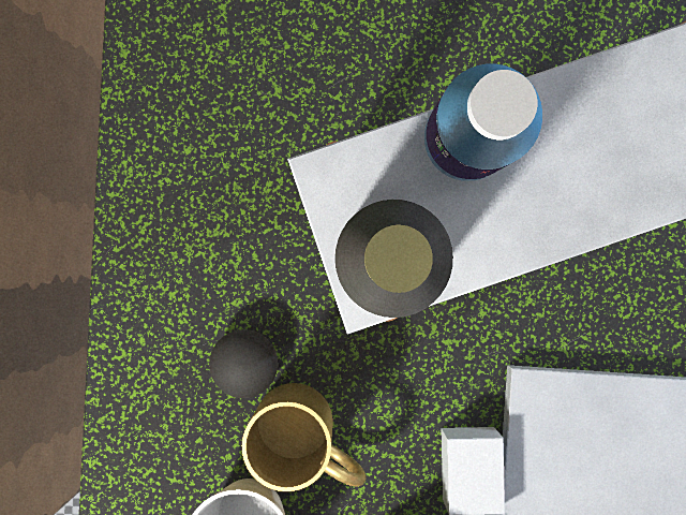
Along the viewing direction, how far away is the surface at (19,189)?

115.3cm

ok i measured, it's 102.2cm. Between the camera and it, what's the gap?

102.2cm

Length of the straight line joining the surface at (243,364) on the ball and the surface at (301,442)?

8.9cm

